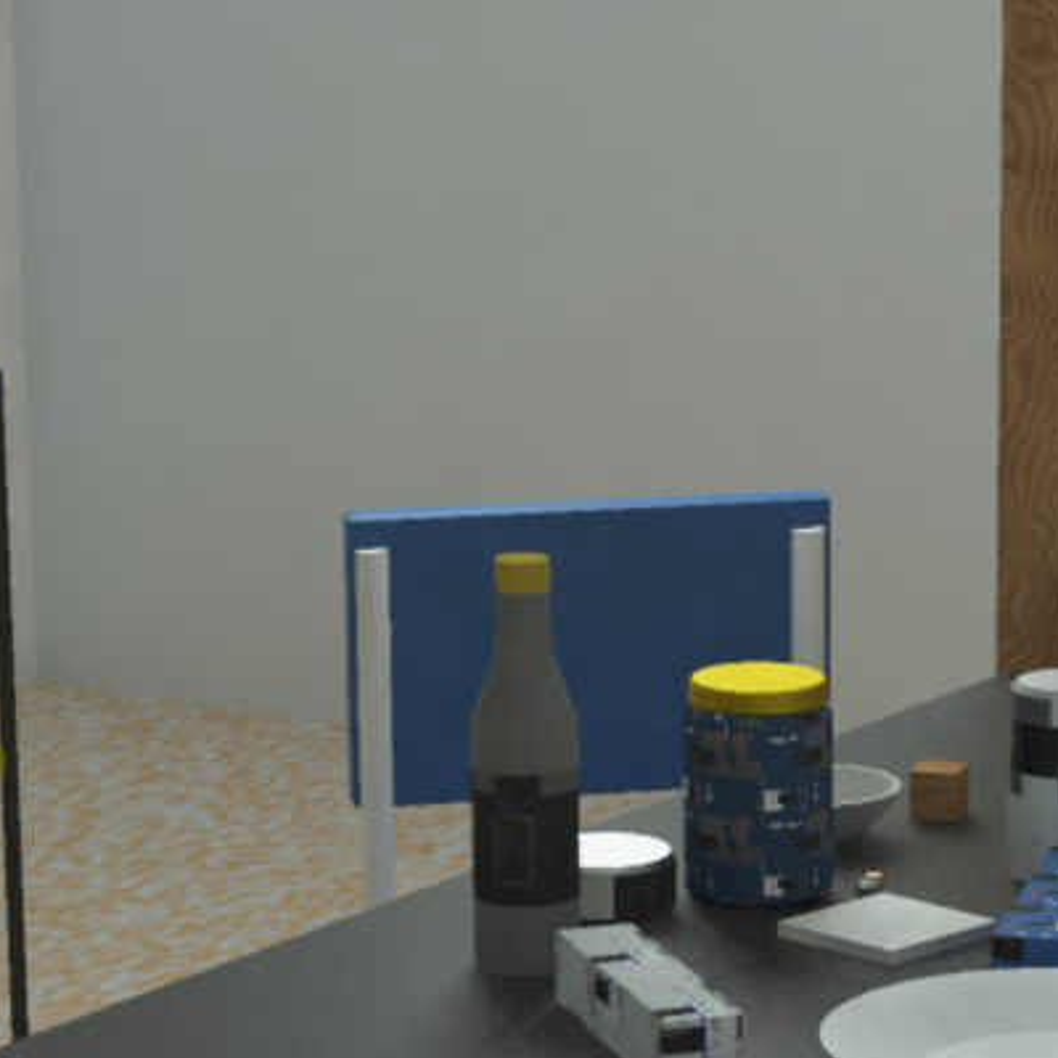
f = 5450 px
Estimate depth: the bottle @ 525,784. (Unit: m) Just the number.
3
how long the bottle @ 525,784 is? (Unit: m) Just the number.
0.2
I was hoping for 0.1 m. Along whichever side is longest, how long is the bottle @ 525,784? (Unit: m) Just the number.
0.2
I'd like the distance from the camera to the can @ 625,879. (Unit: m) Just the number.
3.1
